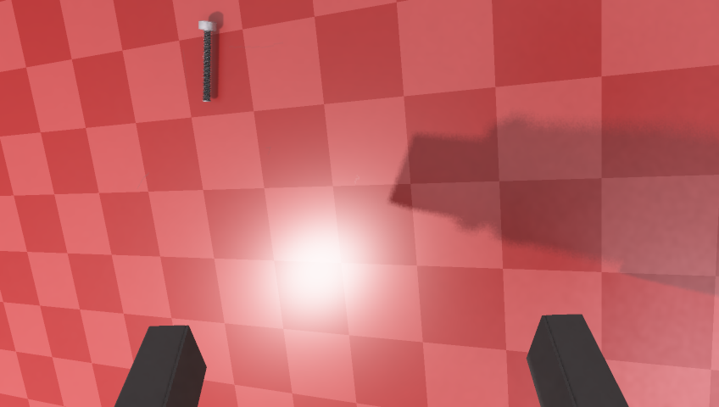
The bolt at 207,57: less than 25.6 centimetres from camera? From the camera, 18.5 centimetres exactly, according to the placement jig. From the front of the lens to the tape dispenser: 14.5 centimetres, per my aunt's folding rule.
Yes.
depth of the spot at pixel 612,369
15.9 centimetres.
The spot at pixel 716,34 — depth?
13 centimetres.
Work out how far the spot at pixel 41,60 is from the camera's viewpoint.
22.2 centimetres.
